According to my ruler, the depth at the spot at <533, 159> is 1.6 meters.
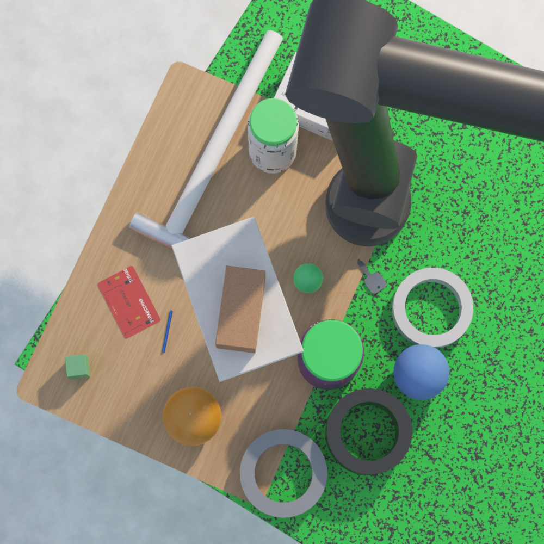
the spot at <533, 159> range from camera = 1.6 meters
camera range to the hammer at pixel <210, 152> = 1.58 meters
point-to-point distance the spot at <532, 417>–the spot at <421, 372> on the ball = 0.16 meters
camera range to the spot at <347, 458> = 1.5 meters
